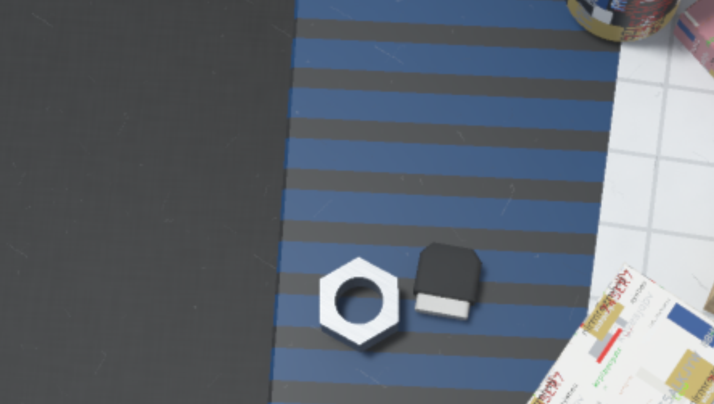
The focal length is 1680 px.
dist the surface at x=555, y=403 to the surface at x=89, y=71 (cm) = 96.2
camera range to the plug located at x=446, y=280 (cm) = 83.9
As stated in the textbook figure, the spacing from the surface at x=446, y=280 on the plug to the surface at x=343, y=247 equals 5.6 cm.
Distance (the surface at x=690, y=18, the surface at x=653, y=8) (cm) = 2.6
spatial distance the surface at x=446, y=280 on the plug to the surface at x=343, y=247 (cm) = 5.6
